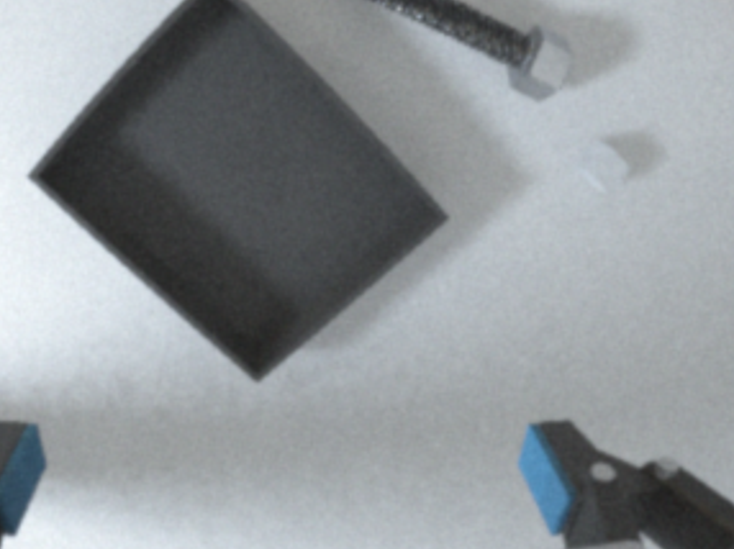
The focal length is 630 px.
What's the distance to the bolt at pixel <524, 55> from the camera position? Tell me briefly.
About 286mm.
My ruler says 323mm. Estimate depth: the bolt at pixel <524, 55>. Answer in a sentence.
That's given as 323mm.
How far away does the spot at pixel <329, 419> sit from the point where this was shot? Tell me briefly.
Depth: 423mm.
